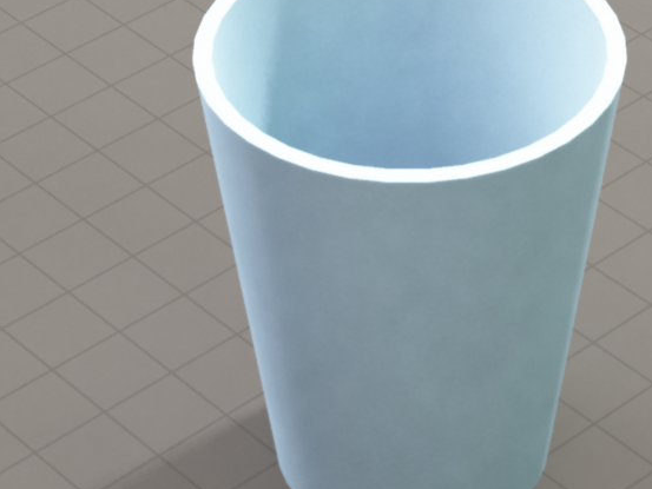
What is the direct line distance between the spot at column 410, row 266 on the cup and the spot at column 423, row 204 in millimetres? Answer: 15
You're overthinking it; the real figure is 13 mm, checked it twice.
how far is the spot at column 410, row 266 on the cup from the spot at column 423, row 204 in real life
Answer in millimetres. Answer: 13
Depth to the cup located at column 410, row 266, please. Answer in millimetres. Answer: 417
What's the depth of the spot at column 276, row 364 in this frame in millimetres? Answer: 448
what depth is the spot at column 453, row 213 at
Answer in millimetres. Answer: 410
